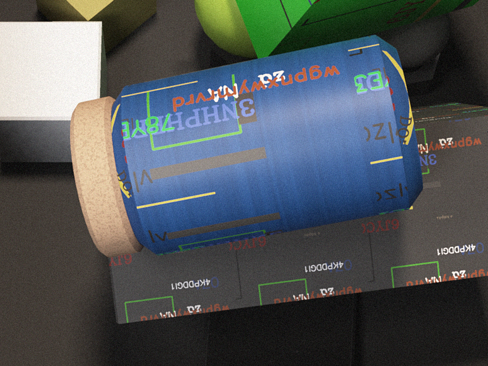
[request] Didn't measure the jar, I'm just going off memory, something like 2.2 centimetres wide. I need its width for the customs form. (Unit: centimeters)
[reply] The true width of the jar is 6.2 centimetres.
